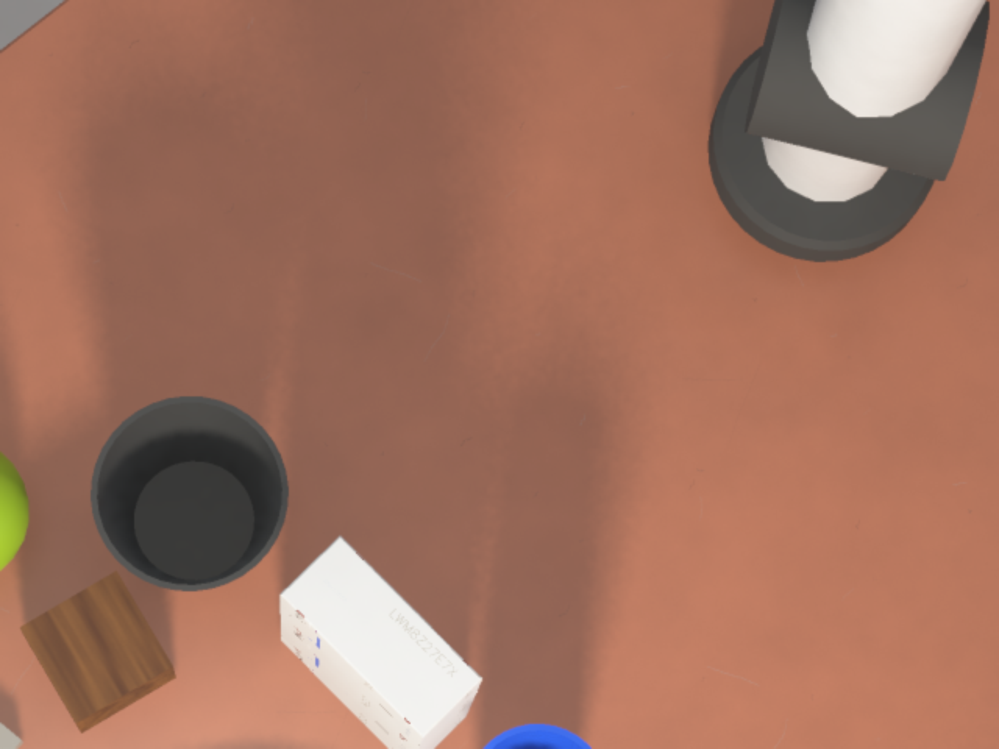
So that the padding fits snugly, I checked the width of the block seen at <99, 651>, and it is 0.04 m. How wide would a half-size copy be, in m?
0.02 m

